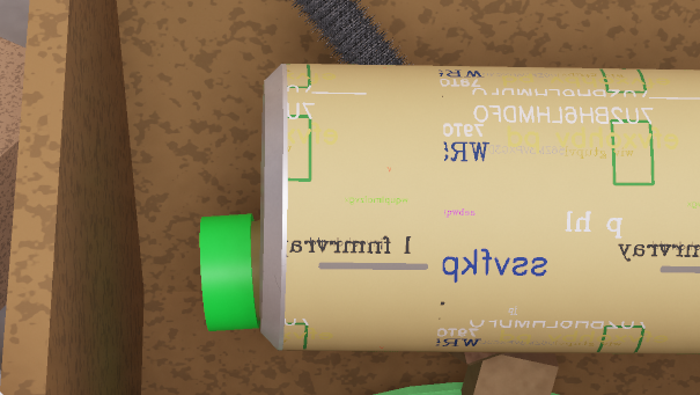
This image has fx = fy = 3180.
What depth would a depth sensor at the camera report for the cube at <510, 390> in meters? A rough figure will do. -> 0.87 meters from the camera.
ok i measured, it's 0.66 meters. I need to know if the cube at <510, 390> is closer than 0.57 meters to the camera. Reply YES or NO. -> NO.
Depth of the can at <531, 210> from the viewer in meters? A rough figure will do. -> It's 0.54 meters away.
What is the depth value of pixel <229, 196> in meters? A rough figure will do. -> It's 0.73 meters away.
